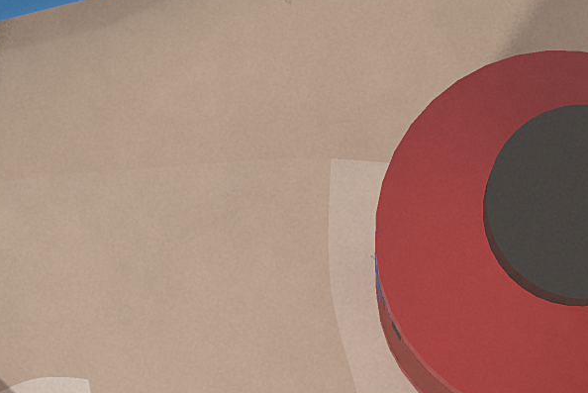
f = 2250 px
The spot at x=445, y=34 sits 48.9 cm from the camera.
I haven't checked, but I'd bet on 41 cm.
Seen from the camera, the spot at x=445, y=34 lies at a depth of 48.9 cm.
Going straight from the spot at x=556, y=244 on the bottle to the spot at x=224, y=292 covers 15.3 cm.
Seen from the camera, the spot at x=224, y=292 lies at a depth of 48.3 cm.
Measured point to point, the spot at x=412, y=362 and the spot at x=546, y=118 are 8.7 cm apart.
